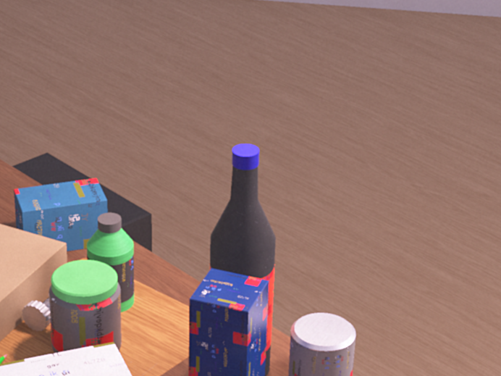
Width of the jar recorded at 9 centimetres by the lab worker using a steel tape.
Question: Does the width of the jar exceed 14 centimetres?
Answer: no

